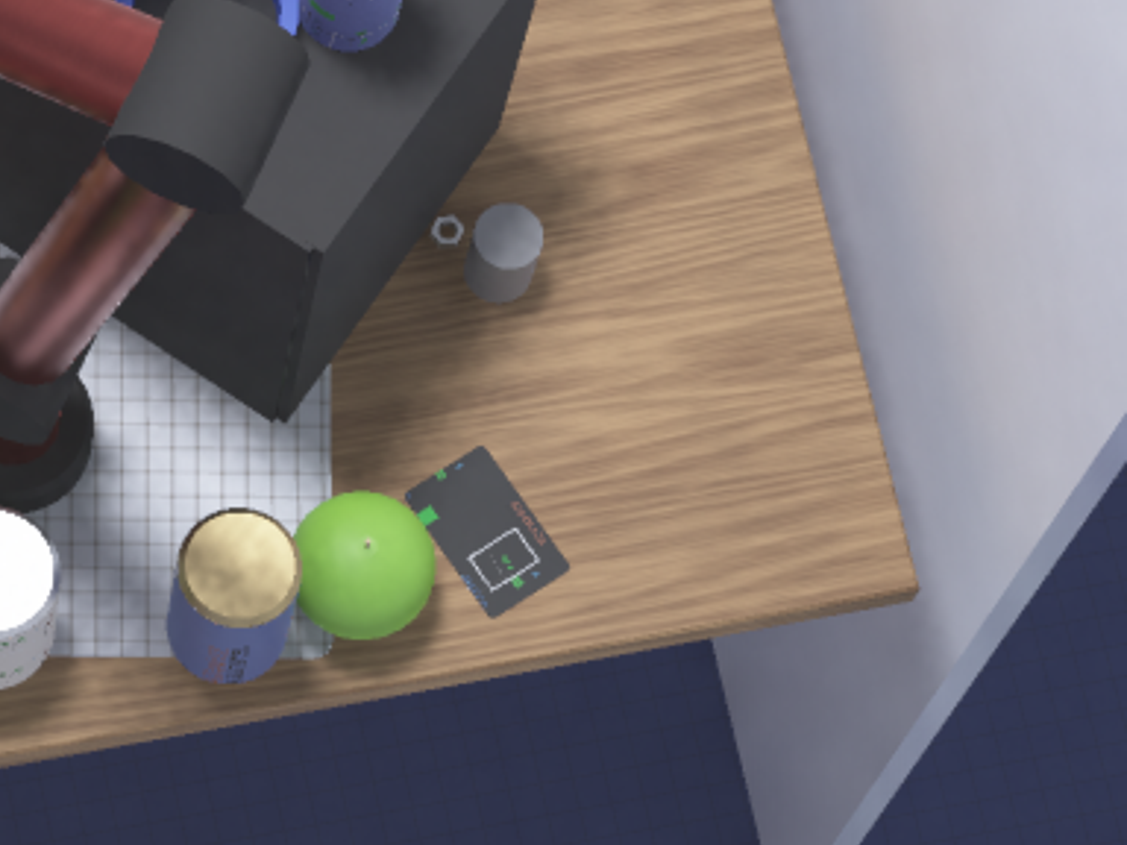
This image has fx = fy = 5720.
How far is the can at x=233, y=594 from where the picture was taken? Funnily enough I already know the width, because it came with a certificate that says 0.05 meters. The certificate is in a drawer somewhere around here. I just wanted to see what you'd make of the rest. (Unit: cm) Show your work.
Physical span ≈ 5.0 cm (from the question)
Edge pixels: (174, 581), (291, 610)
Apparent span = √((291 - 174)² + (610 - 581)²) = 121 px
Depth = focal length · physical span / apparent span = 5720 · 5.0 / 121 = 236.4 cm
